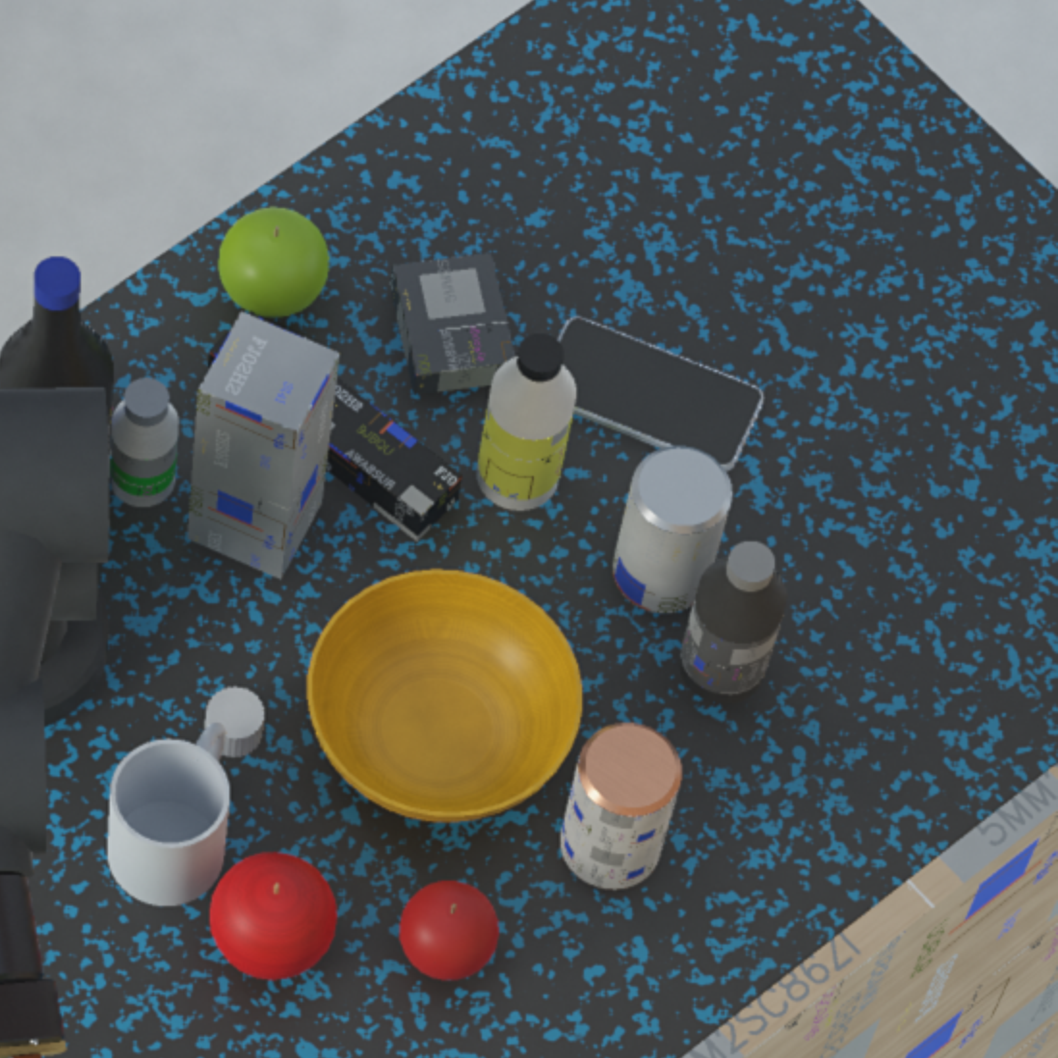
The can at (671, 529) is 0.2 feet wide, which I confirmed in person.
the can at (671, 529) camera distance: 10 feet
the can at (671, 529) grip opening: 0.2 feet
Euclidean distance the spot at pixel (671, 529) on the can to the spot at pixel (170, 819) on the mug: 1.2 feet
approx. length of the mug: 0.3 feet
